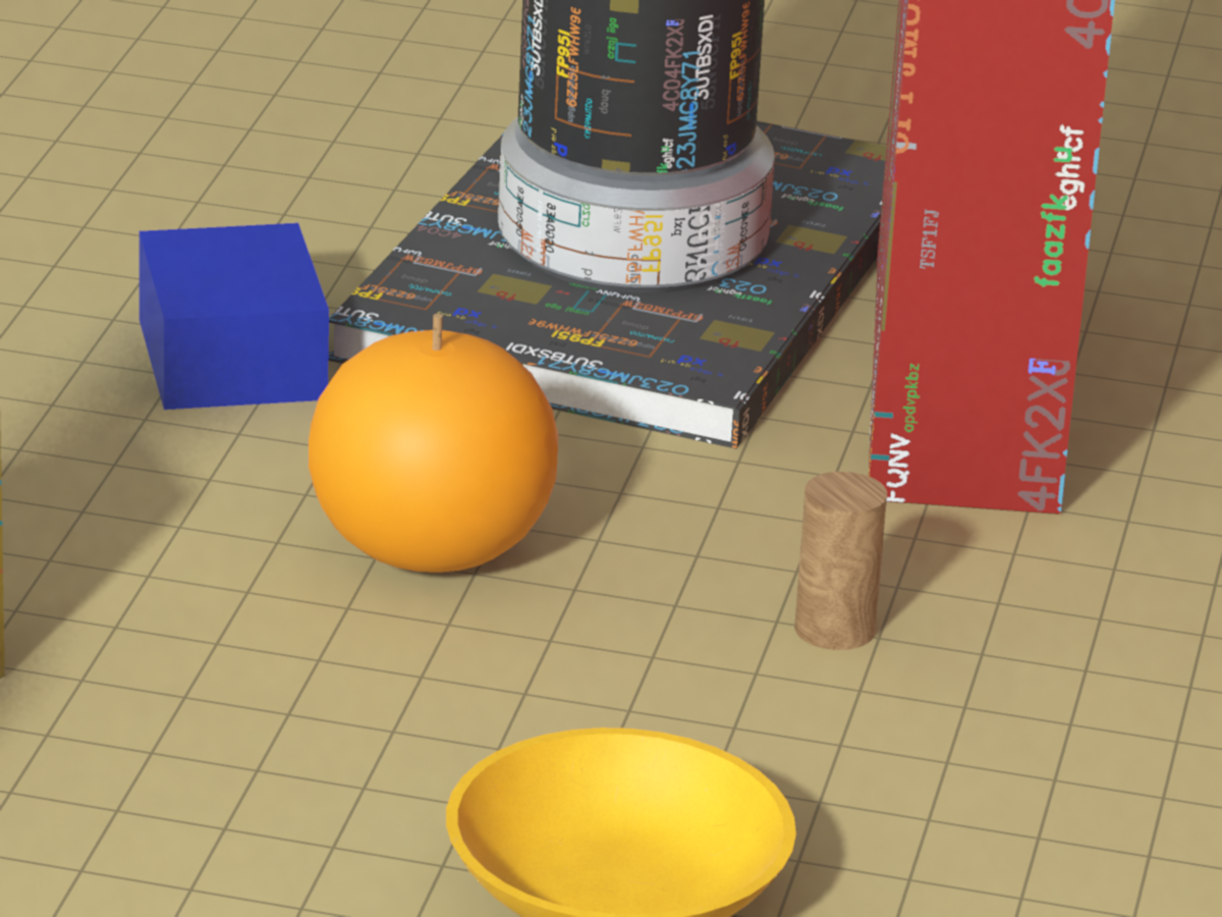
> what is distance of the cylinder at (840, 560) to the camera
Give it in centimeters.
131 cm.
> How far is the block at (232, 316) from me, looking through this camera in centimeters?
142 cm.
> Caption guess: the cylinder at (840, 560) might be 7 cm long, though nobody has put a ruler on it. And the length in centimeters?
5 cm.
